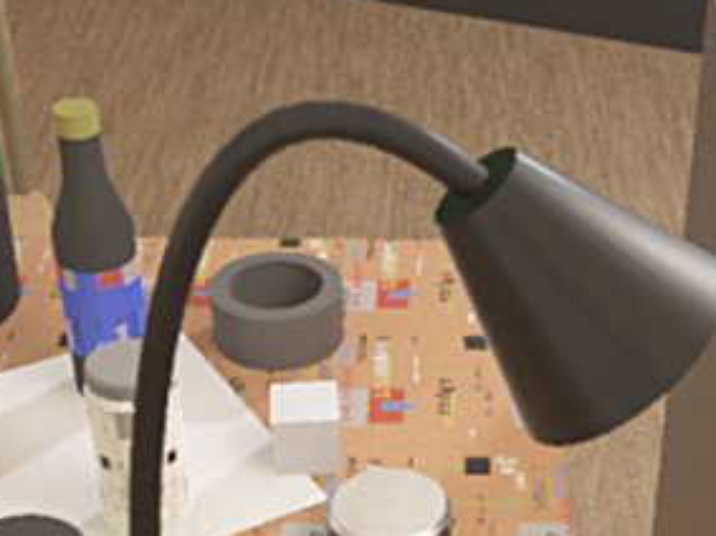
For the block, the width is 46 mm.
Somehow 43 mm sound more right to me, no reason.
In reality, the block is 46 mm wide.
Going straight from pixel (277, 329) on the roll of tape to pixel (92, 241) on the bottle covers 165 mm.
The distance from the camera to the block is 1129 mm.
